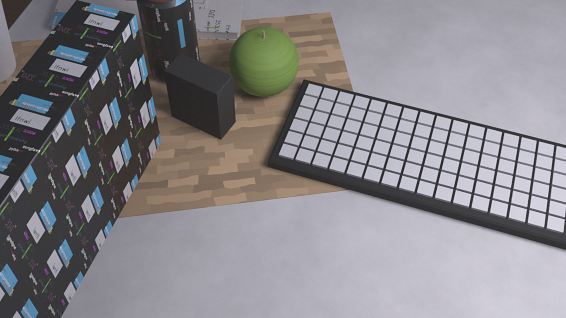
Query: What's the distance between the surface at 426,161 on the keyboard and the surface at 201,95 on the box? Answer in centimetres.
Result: 25.2 centimeters
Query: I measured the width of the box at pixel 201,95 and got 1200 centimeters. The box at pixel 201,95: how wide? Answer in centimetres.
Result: It looks closer to 8.5 centimeters, so I'd double-check that 1200 centimeters.
